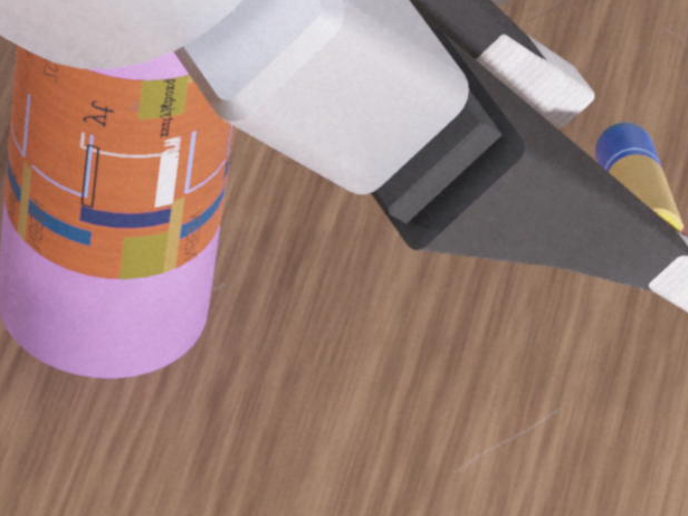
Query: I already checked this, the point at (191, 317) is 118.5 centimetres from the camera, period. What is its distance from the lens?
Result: 118.5 centimetres.
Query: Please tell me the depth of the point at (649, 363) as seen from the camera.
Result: 121.5 centimetres.
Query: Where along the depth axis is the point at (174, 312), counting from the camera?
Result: 117.4 centimetres.
